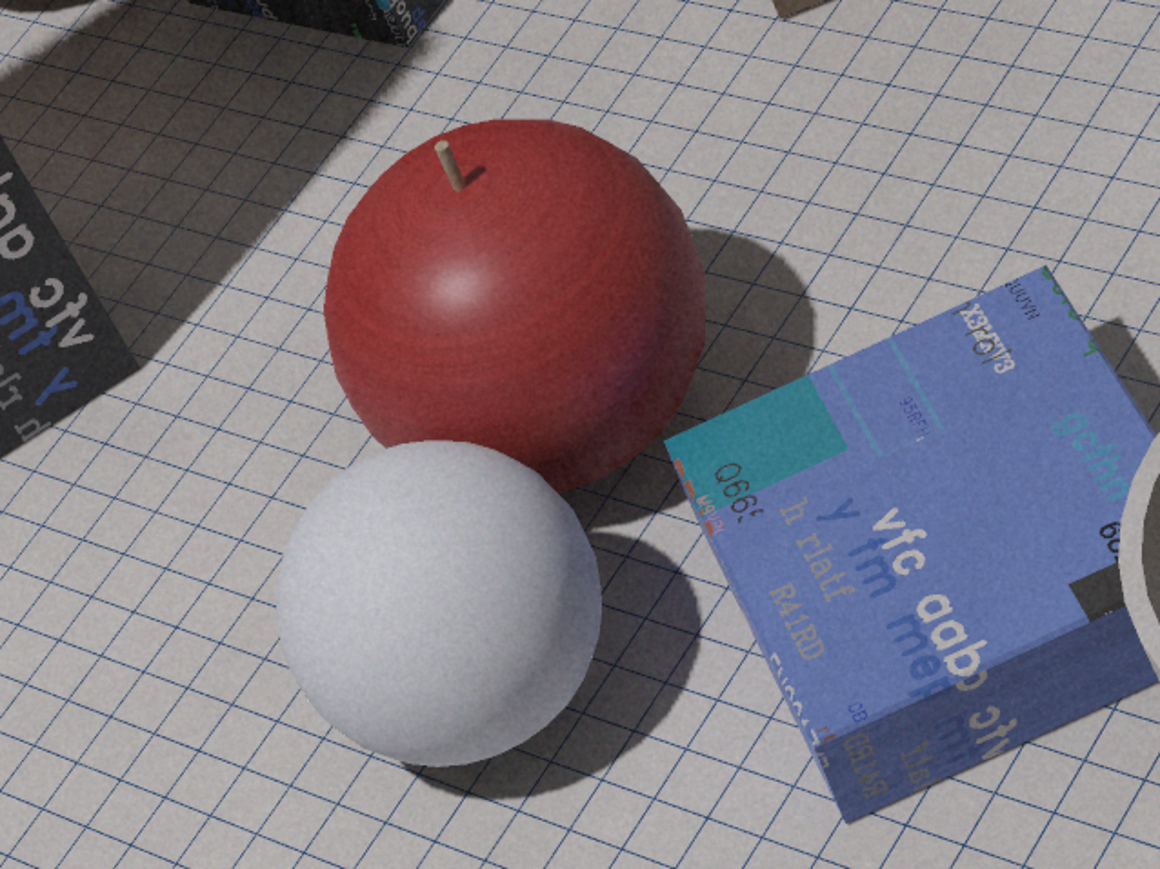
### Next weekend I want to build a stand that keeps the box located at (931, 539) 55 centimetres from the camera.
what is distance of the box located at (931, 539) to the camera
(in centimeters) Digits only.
53.9

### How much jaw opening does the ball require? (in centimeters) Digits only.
5.5

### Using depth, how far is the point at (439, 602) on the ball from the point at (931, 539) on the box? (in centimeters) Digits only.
8.4

